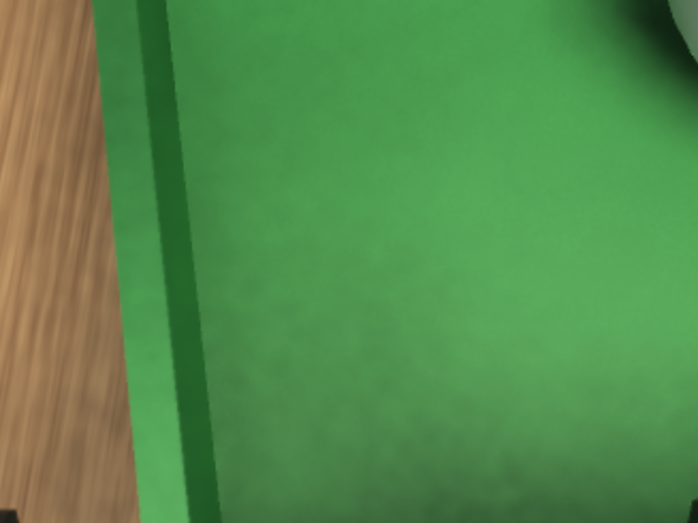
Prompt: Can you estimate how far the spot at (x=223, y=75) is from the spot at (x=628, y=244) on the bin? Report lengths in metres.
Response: 0.072

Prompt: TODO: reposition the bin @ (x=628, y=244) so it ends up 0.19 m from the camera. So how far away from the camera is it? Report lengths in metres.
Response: 0.175

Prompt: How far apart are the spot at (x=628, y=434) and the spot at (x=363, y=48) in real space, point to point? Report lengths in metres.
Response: 0.076

